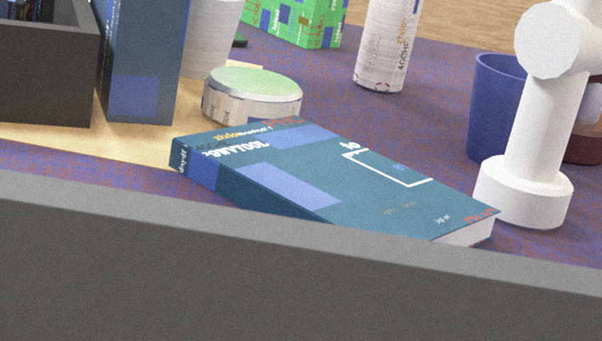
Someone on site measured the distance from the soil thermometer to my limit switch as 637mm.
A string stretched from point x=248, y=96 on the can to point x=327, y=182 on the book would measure 144mm.
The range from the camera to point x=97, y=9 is 803mm.
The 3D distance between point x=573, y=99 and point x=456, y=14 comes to 3073mm.
